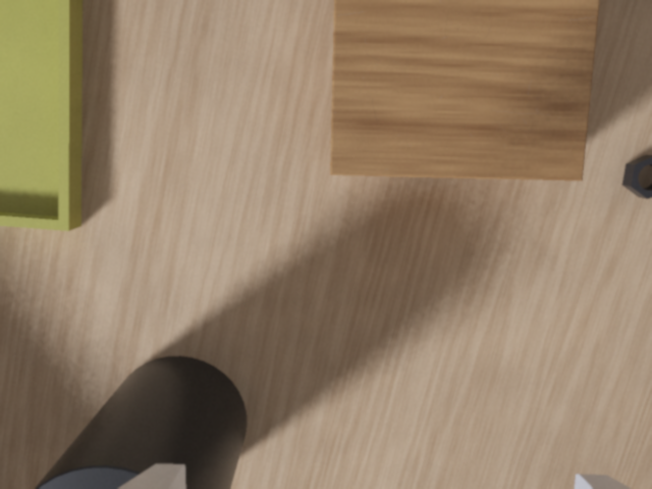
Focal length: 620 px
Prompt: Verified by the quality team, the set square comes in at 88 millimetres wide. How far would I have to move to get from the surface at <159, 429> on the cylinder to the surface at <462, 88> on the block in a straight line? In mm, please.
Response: 129 millimetres.

